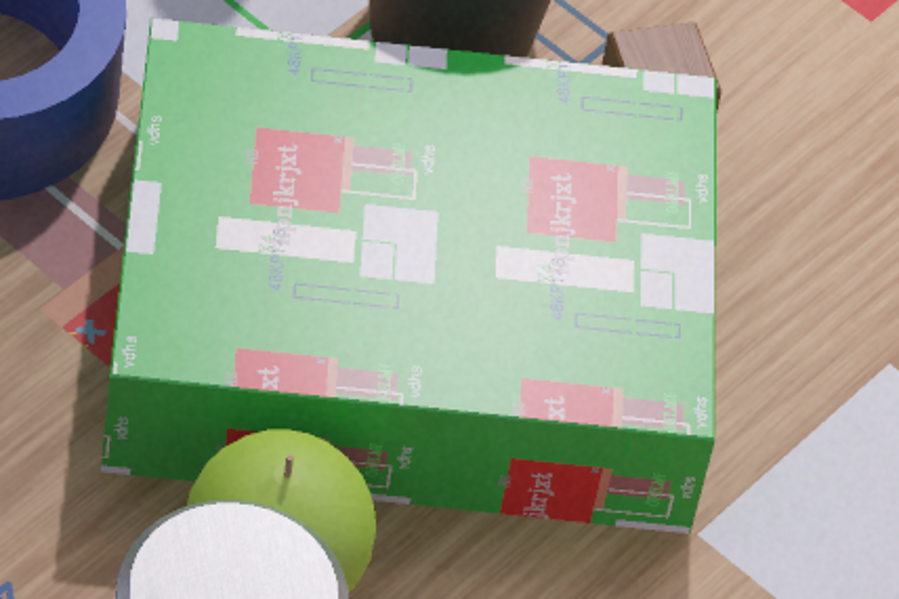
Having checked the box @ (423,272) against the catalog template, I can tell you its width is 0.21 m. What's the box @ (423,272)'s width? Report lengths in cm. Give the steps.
Real size ~ 21.0 cm (as stated)
There's nothing to calculate: the width is 21.0 cm.
